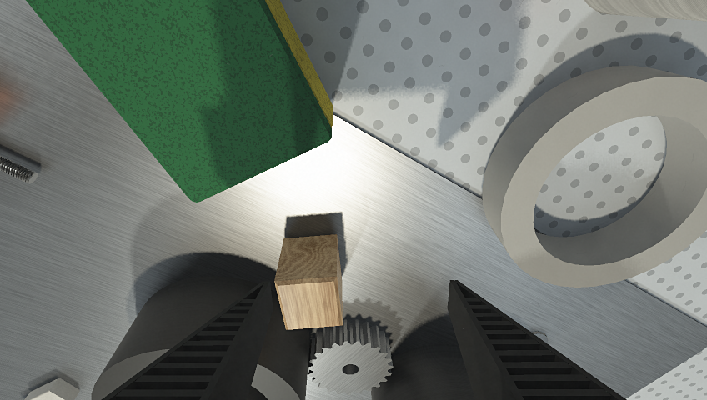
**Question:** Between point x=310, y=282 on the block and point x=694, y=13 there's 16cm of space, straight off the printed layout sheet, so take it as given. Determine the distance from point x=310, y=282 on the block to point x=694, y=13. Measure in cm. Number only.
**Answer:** 16

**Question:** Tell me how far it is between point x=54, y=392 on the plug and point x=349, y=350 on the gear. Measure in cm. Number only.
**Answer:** 20

